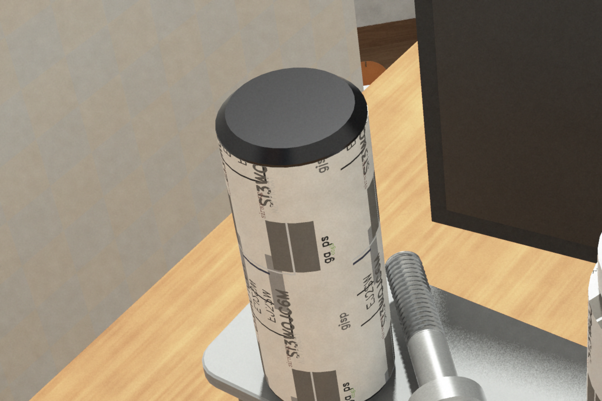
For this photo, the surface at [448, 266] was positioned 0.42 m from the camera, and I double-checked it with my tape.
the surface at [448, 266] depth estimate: 0.42 m.
